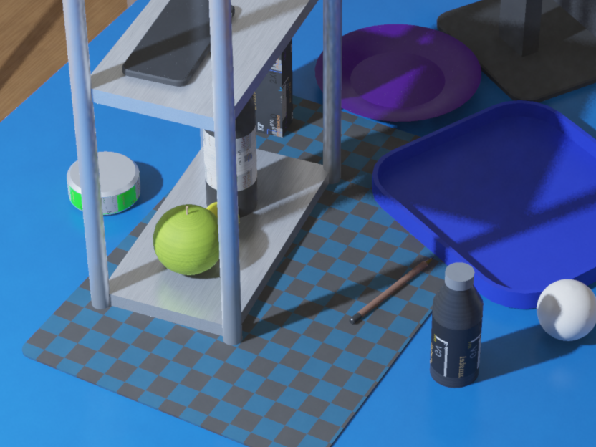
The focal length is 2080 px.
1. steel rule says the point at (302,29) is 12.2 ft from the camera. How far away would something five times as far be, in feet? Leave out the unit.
61
